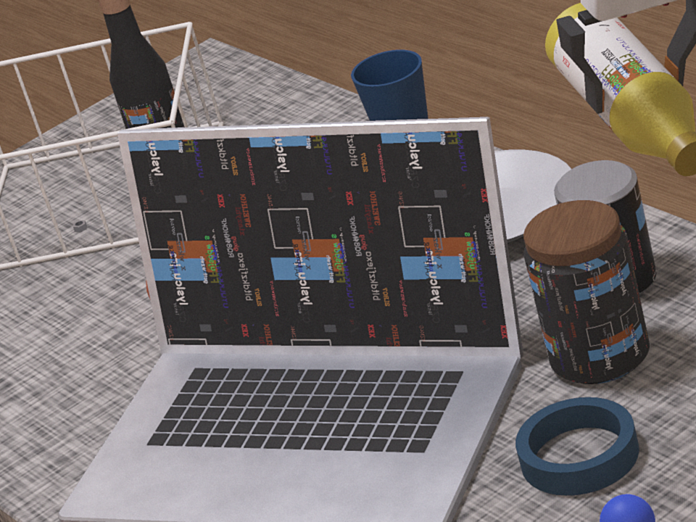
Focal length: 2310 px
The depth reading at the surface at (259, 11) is 4.44 metres.
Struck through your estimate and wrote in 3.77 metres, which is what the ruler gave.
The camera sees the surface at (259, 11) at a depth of 3.77 metres.
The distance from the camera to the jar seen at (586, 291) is 1.62 metres.
